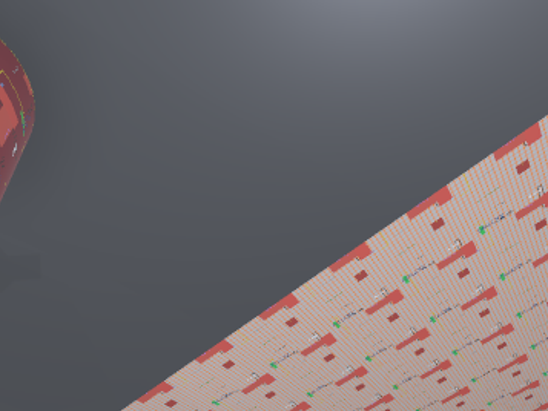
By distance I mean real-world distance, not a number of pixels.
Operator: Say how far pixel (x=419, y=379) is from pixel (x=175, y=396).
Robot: Approx. 96.4 cm
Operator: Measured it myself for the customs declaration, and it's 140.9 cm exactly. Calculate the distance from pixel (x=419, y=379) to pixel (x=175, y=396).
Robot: 140.9 cm
